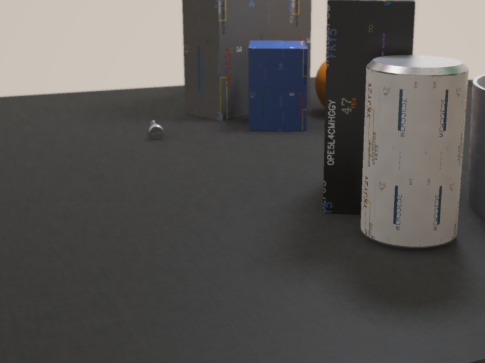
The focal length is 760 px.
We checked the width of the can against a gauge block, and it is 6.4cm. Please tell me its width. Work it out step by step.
True size = 6.4 cm (your figure)
There's nothing to calculate: the width is 6.4 cm.
